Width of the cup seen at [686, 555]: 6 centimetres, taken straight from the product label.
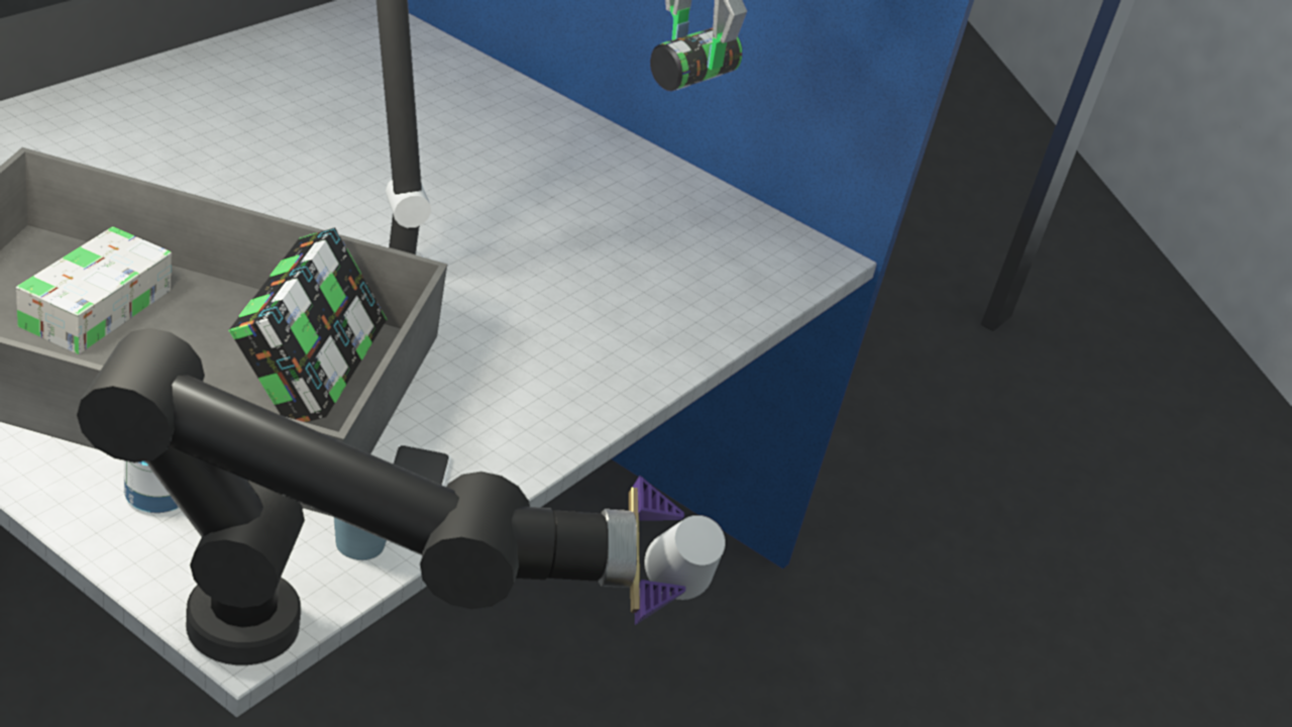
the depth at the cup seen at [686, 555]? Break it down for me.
Real span ≈ 6.0 cm (your figure)
Edge pixels: (660, 536), (714, 573)
Span in pixels = √((714 - 660)² + (573 - 536)²) = 65 px
Focal length ≈ 1630 px
Depth = focal length × real span / span in pixels = 1630 × 6.0 / 65 = 150.5 cm
